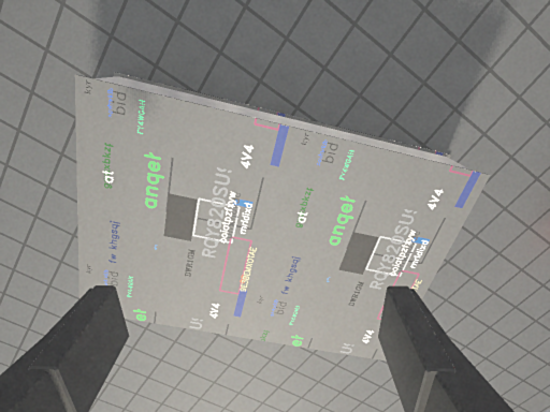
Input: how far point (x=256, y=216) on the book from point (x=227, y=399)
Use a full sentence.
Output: The vector from point (x=256, y=216) on the book to point (x=227, y=399) has a length of 18.2 cm.
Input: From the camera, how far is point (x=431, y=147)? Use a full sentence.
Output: Point (x=431, y=147) is at a depth of 16.6 cm.
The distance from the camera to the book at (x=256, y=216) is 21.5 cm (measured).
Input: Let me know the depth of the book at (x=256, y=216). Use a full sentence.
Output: The distance from the camera to the book at (x=256, y=216) is 21.5 cm.
